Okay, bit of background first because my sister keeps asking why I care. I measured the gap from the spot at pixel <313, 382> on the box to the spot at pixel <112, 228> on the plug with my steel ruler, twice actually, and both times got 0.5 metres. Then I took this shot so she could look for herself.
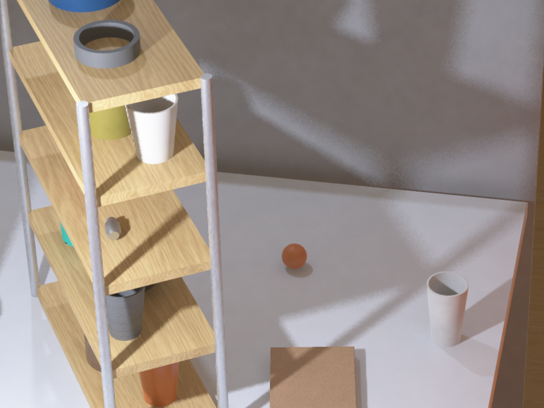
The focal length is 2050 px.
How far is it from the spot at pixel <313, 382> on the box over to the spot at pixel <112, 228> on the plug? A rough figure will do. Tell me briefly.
It's 0.5 metres, as stated.
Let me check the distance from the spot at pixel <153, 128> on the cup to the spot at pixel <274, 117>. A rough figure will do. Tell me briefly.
Straight line: 1 metre.
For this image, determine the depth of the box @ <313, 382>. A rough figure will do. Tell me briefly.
The depth is 3.7 metres.
